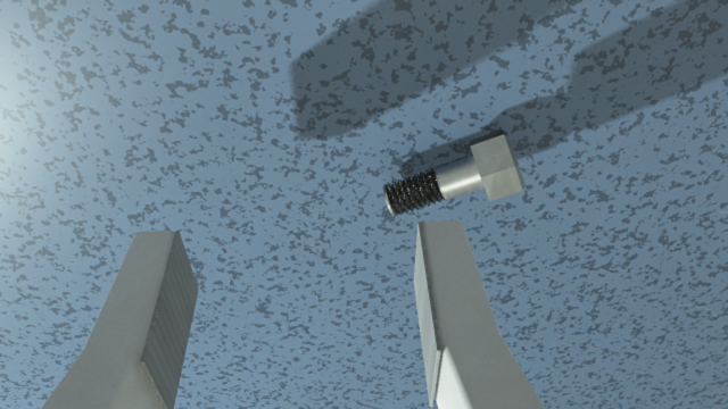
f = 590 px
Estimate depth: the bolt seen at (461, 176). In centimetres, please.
Close to 12.2 cm.

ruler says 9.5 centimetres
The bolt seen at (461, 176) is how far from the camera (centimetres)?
The answer is 9.5 cm.

